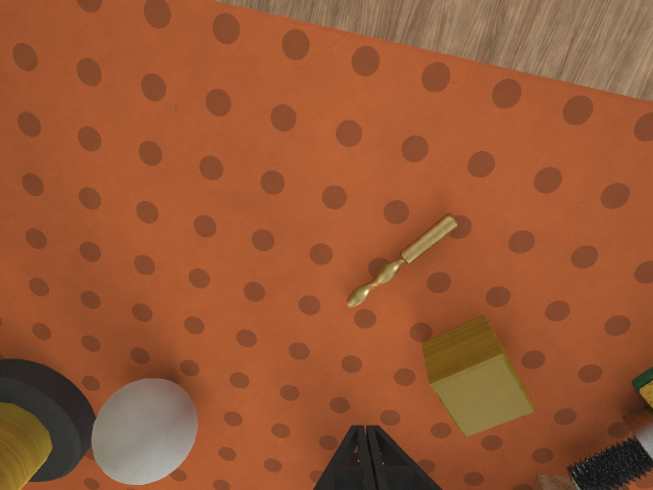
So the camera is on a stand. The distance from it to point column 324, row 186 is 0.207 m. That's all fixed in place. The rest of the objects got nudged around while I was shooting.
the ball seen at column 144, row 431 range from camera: 0.217 m
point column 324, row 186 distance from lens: 0.207 m
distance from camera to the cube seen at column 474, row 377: 0.194 m
